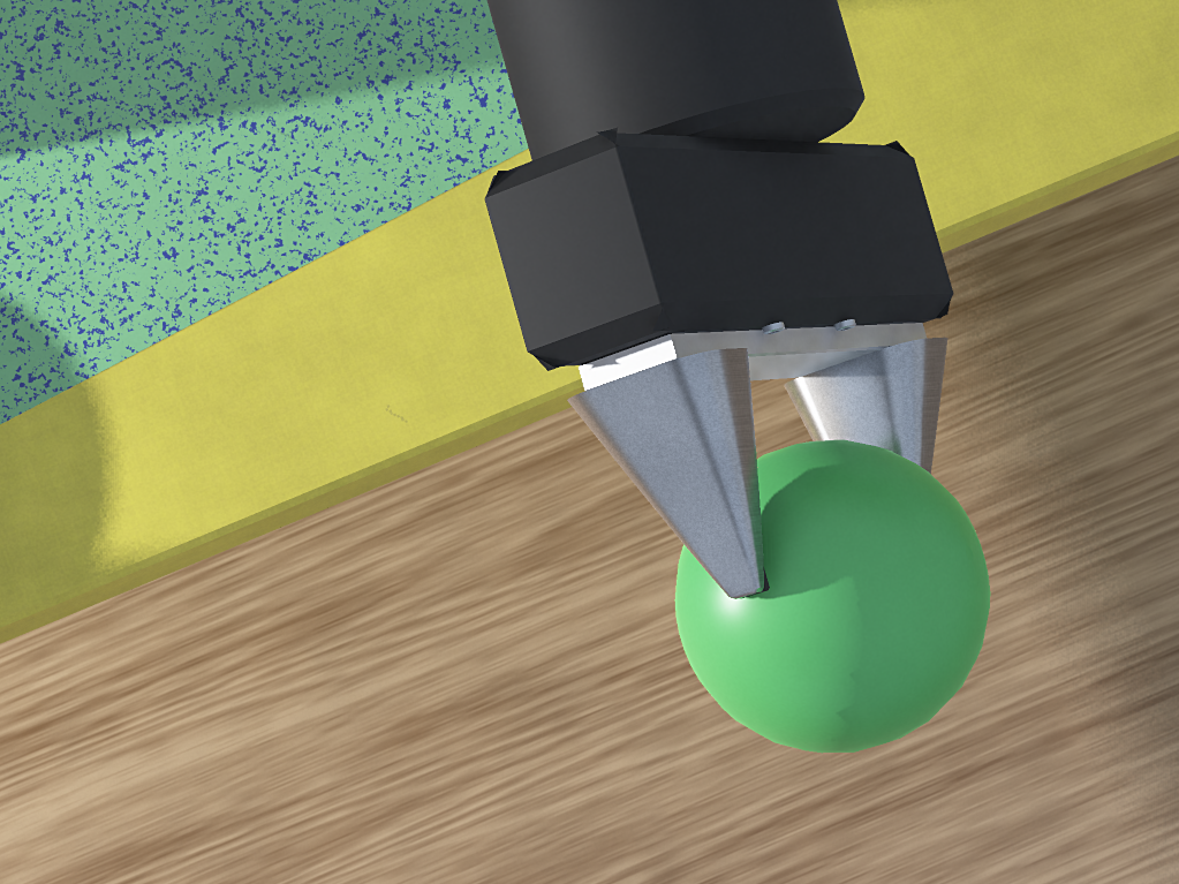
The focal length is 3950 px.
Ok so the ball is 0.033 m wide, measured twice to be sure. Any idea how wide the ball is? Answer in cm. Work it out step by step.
Physical span = 3.3 cm, as given
There's nothing to calculate: the width is 3.3 cm.
